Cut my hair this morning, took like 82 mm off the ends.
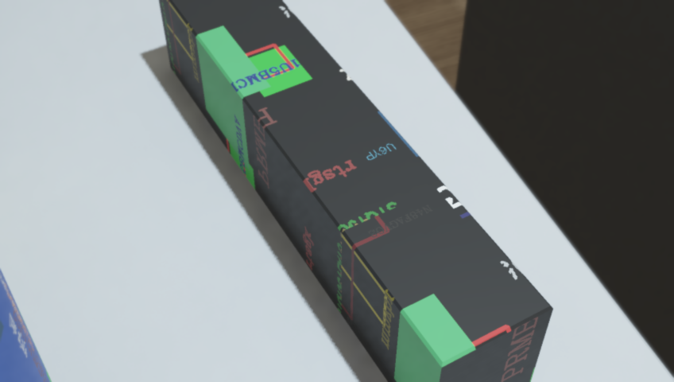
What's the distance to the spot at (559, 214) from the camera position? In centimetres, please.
107.2 cm.
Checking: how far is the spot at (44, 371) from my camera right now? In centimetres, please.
20.6 cm.
